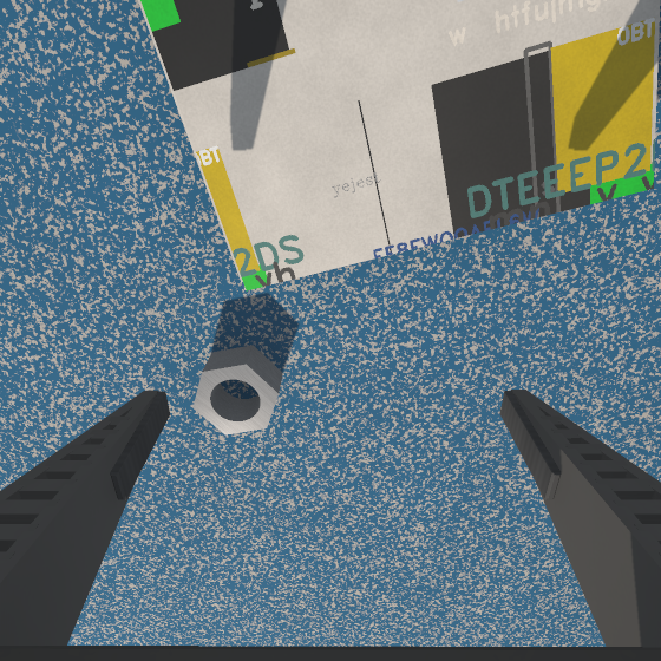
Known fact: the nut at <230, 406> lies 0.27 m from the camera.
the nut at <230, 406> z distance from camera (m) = 0.27
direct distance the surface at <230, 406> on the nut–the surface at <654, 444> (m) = 0.269
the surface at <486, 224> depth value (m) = 0.204
